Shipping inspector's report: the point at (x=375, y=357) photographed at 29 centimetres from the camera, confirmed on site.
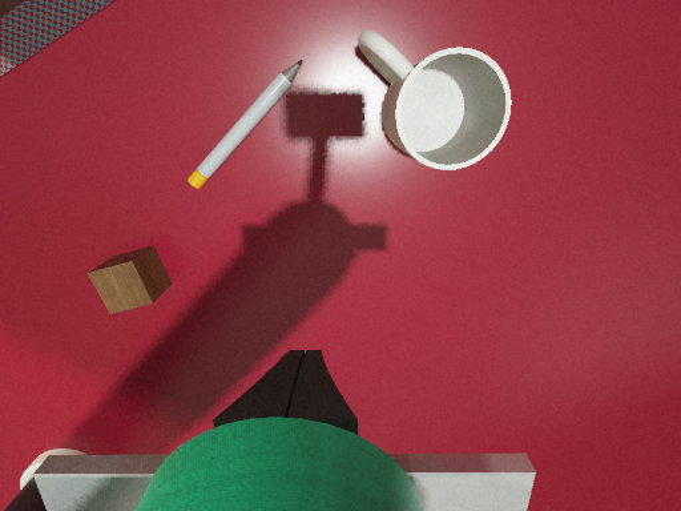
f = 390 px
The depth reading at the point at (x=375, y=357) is 29 centimetres.
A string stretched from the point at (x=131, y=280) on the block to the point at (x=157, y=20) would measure 15 centimetres.
